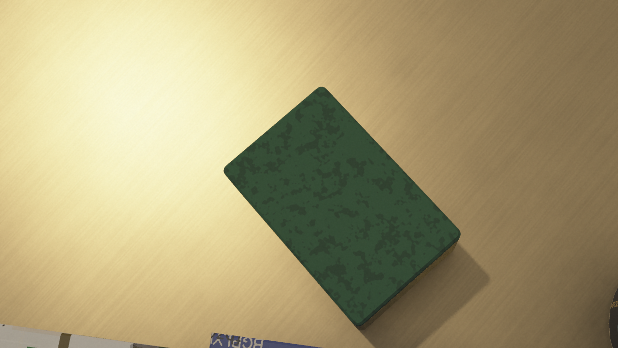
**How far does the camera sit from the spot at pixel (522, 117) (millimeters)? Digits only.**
366

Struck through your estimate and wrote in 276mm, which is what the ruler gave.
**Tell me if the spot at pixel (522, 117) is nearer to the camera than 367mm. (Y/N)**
Y

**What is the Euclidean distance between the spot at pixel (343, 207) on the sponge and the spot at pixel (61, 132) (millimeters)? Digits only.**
116

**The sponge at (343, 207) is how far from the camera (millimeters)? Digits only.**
246

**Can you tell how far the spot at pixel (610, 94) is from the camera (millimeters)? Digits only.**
275

